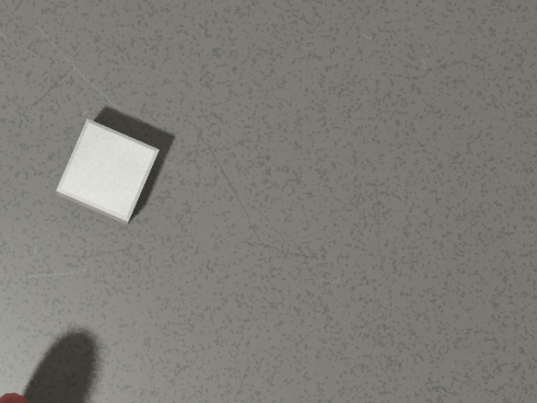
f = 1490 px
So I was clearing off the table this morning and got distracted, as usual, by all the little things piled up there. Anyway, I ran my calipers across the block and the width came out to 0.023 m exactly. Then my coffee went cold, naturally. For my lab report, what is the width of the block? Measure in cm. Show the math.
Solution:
True size ≈ 2.3 cm (from the question)
Answer: 2.3 cm
